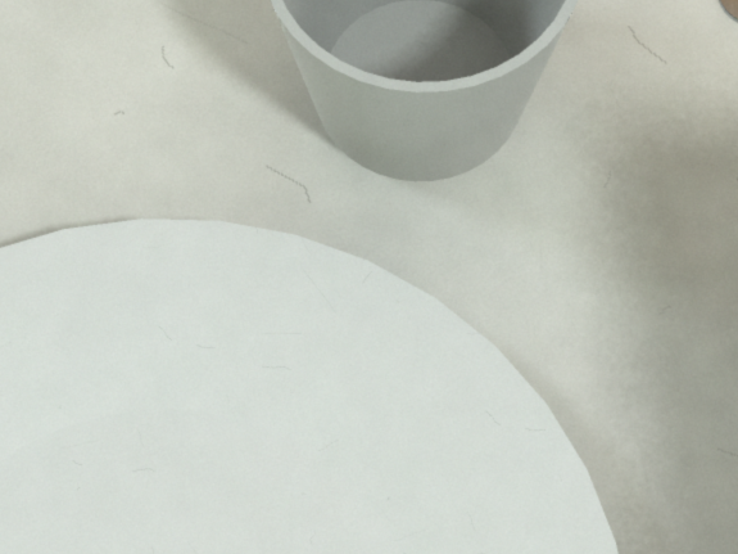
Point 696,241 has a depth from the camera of 77.2 cm.
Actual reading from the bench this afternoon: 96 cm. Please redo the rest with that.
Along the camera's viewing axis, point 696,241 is 96 cm out.
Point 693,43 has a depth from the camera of 99.4 cm.
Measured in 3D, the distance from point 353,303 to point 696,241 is 12.4 cm.
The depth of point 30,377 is 92.6 cm.
